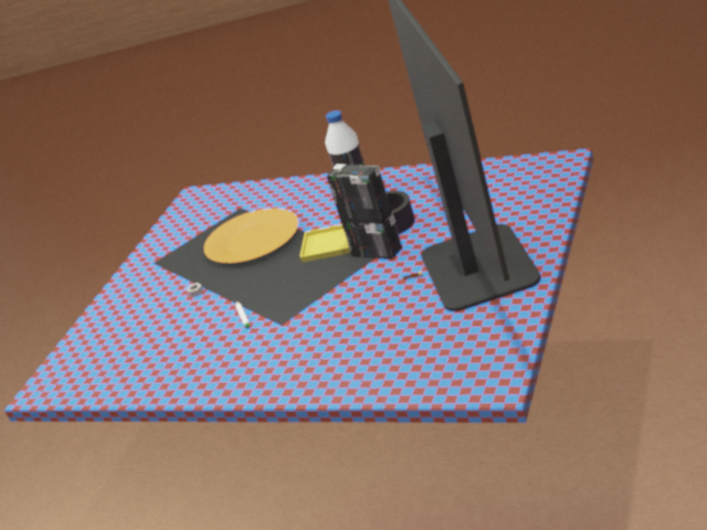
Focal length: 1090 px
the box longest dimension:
18 cm
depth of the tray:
211 cm
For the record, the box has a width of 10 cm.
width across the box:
10 cm
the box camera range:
201 cm
